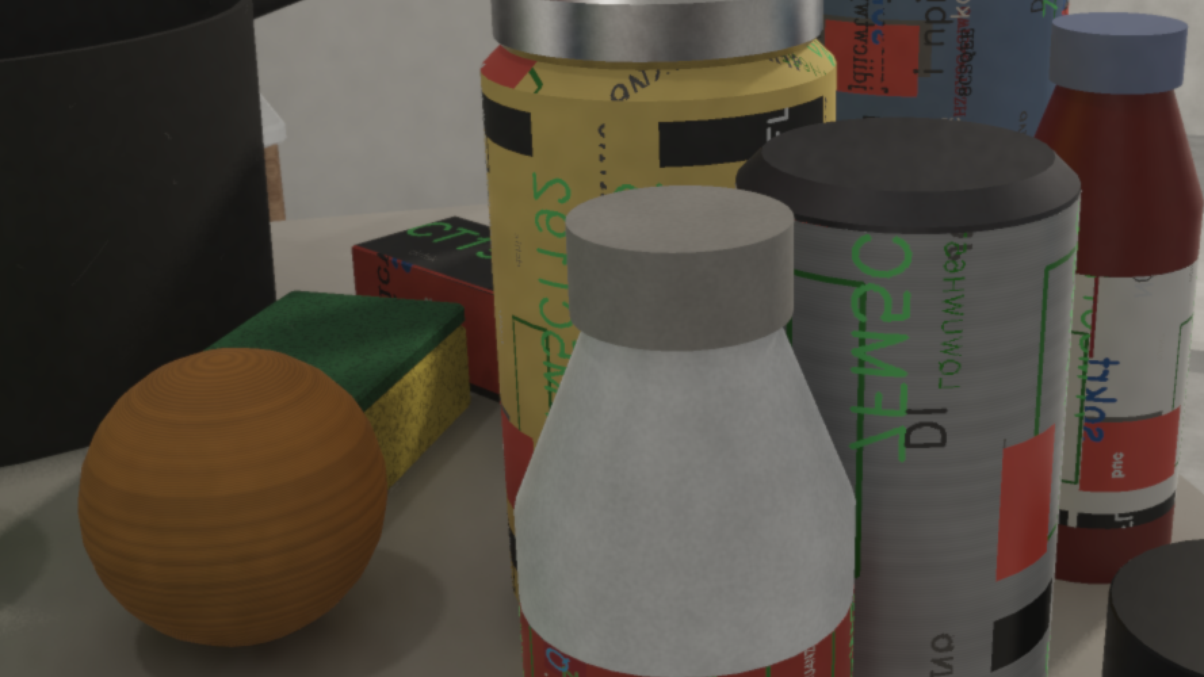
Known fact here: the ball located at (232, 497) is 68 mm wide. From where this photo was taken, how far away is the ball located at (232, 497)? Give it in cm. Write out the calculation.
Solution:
Actual span ≈ 6.8 cm (as stated)
Edge pixels: (79, 497), (386, 497)
Span in pixels = 386 − 79 = 307 px
Focal length ≈ 1570 px
Depth = focal length × actual span ÷ span in pixels = 1570 × 6.8 ÷ 307 = 34.8 cm
